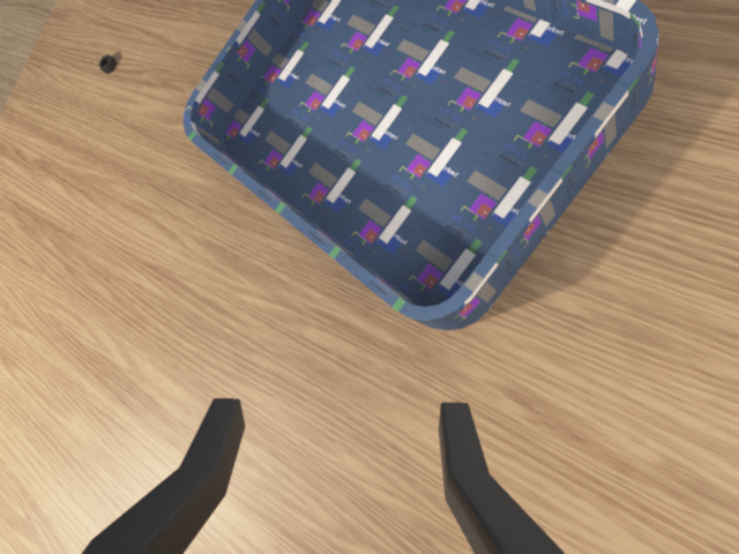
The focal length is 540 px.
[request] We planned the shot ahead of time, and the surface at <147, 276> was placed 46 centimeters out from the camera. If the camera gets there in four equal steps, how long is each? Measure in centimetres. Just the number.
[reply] 11.5
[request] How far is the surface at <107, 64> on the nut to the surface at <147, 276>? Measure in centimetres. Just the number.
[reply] 24.1
